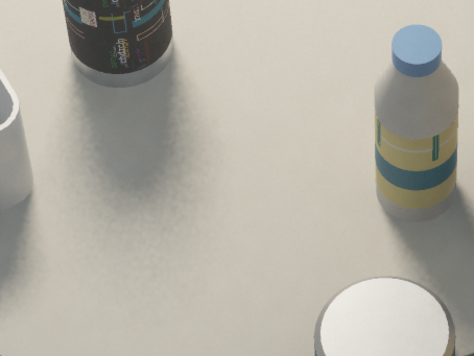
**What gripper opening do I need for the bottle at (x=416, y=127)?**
roughly 0.05 m

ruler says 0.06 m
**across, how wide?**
0.06 m wide.

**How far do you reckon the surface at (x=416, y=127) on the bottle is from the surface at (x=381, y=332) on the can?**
It comes to 0.15 m.

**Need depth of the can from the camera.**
The depth is 1.88 m.

